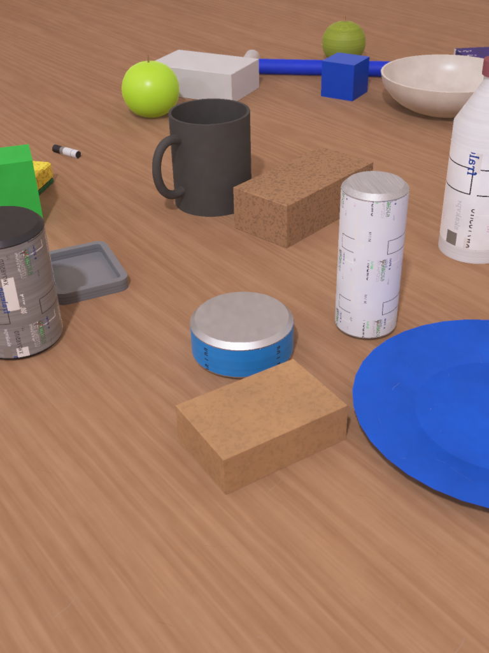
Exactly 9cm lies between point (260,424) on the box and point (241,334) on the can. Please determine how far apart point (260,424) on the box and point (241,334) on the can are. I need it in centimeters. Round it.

9cm

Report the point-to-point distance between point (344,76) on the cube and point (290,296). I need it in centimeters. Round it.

around 50cm

